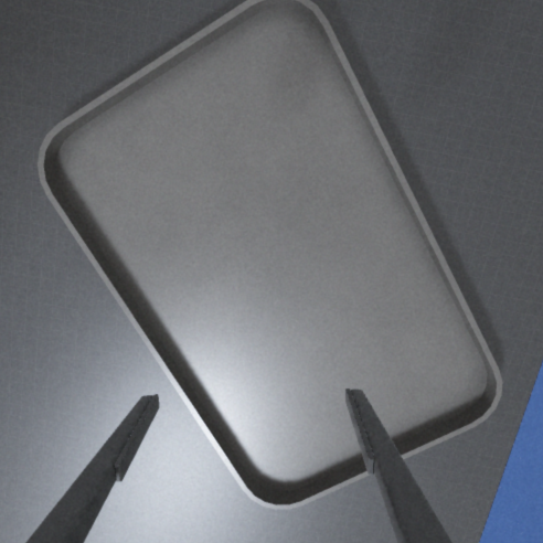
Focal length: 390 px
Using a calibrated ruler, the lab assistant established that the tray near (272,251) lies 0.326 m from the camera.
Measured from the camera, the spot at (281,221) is 0.32 m away.
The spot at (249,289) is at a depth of 0.334 m.
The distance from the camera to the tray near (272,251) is 0.326 m.
